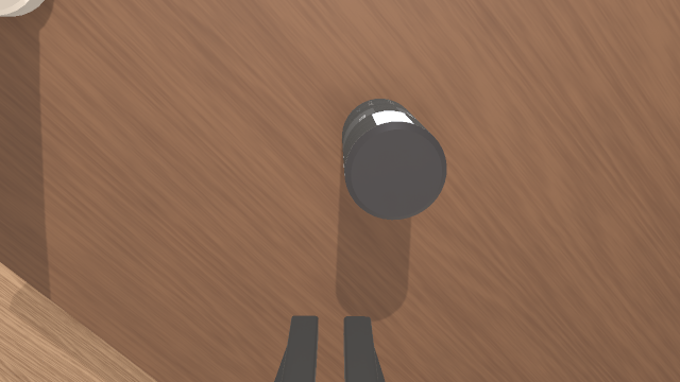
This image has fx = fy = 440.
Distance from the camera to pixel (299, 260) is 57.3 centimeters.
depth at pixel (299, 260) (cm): 57.3
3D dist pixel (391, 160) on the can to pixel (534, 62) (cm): 24.9
